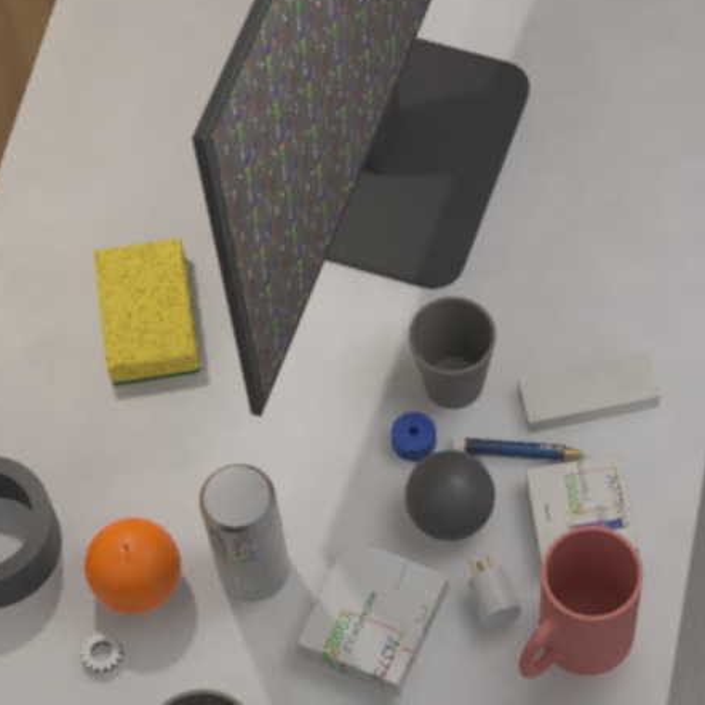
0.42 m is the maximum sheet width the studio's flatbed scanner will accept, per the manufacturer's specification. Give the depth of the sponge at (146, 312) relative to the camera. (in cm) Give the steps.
True span ~ 11.0 cm
Opposite edges: (137, 245), (155, 379)
Span in the image = sqrt((155 - 137)**2 + (379 - 245)**2) = 135 px
Focal length ~ 2350 px
Depth = focal length * true span / span in the image = 2350 * 11.0 / 135 = 191.5 cm
